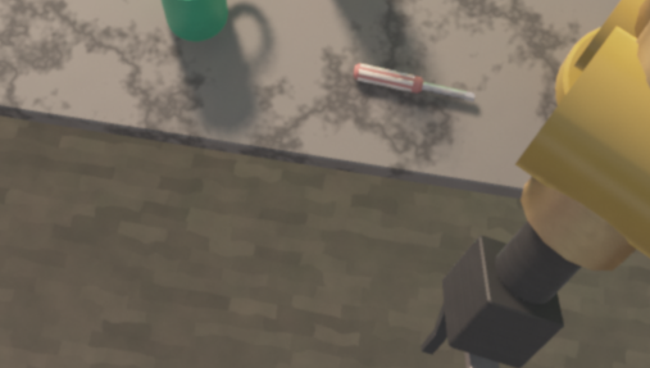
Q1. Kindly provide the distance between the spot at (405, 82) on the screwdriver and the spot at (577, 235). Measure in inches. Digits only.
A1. 16

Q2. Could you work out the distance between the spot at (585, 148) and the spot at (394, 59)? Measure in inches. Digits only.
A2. 18

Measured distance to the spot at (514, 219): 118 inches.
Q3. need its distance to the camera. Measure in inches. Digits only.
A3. 118

